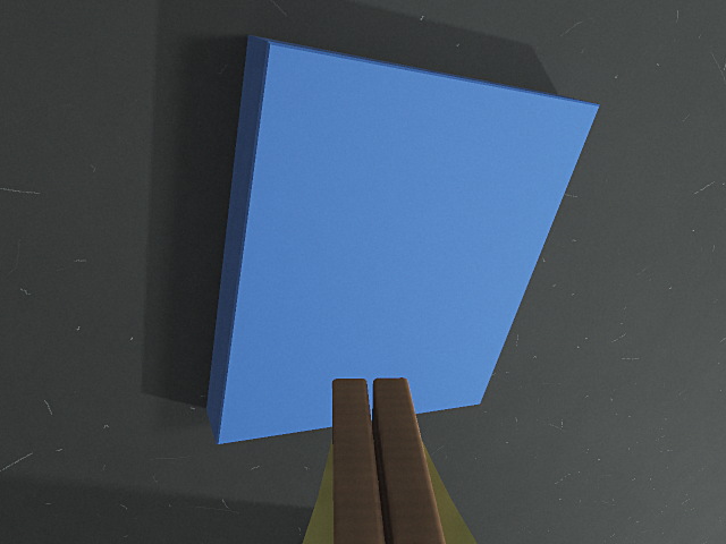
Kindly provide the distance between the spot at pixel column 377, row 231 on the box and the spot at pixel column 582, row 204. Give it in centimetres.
14.3 cm
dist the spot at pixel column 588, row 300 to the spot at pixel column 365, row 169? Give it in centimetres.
21 cm
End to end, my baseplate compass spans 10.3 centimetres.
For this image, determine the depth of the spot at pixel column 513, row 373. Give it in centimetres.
33.6 cm
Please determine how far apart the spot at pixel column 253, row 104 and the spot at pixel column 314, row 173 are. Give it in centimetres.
3.1 cm
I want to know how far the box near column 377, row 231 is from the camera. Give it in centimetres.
20.5 cm
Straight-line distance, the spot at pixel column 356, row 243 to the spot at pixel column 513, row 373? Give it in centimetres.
18.3 cm
